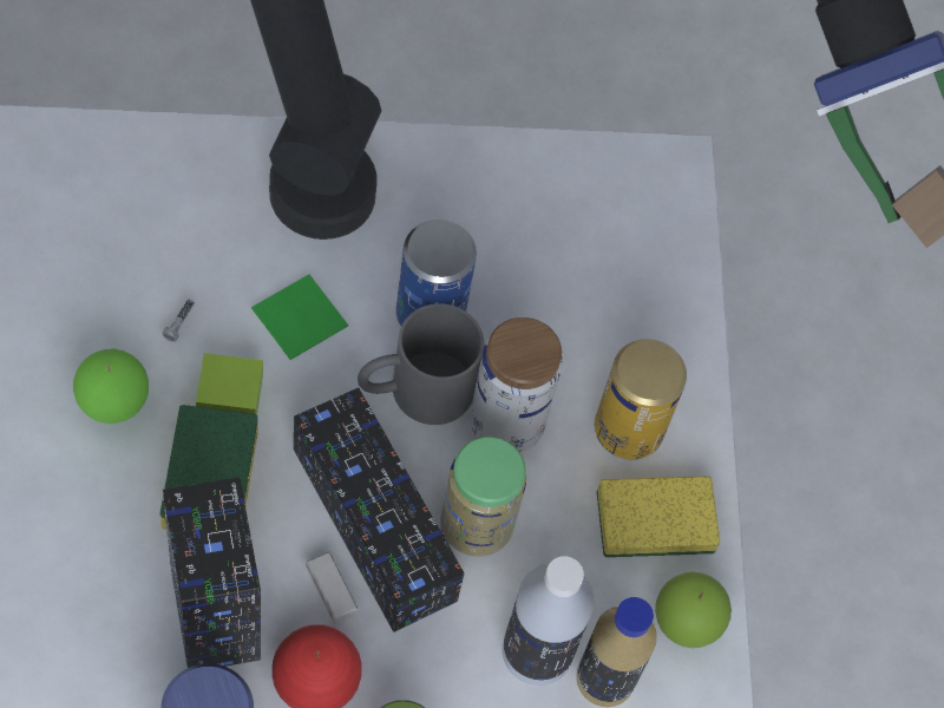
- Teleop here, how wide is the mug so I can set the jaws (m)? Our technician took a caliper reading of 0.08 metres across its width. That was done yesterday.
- 0.08 meters.
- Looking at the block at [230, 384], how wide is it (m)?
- About 0.05 meters.
